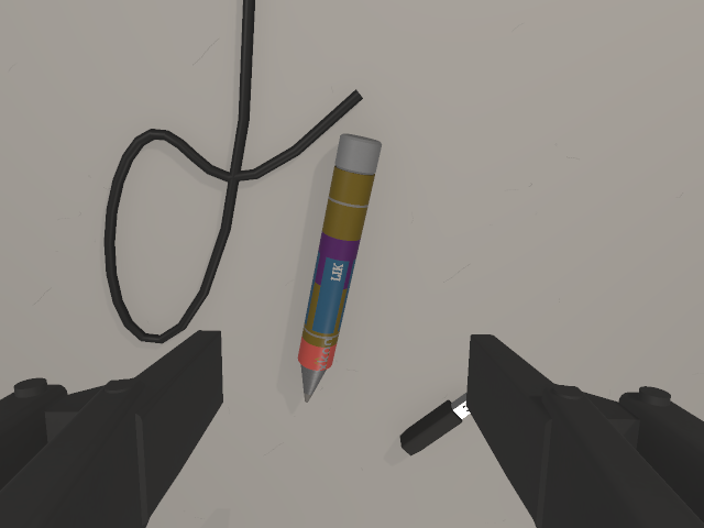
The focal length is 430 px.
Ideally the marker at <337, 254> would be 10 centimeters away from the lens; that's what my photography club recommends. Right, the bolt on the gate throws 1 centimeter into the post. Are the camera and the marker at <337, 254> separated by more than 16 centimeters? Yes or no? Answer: yes
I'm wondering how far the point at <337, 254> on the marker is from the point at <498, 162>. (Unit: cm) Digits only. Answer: 9
